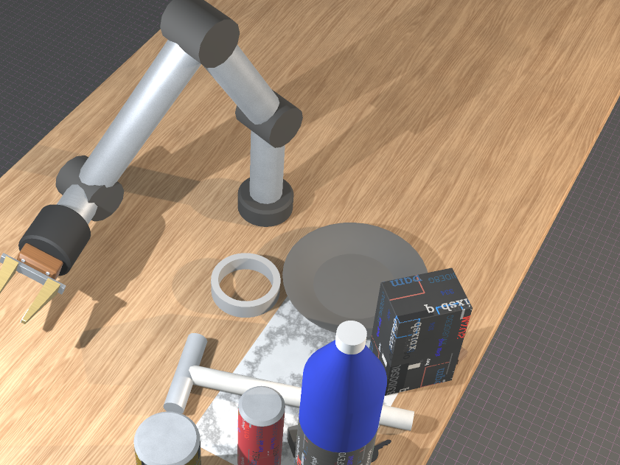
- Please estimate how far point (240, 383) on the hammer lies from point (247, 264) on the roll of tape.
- 8.2 inches.
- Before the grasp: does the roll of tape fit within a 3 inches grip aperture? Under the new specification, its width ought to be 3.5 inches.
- No.
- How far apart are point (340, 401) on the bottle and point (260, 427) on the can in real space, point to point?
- 5.7 inches.
